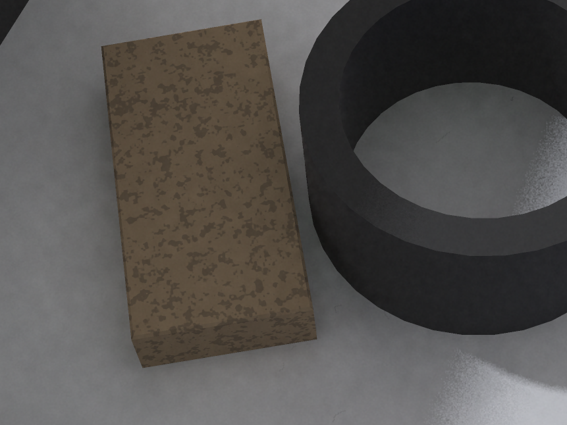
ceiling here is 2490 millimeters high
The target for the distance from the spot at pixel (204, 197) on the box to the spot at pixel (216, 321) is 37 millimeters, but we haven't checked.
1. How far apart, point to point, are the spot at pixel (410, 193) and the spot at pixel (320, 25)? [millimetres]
69 millimeters.
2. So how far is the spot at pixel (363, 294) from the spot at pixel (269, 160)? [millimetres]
48 millimeters.
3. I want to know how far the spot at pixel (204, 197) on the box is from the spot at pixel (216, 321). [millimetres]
40 millimeters.
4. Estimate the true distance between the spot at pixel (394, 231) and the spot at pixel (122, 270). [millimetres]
95 millimeters.
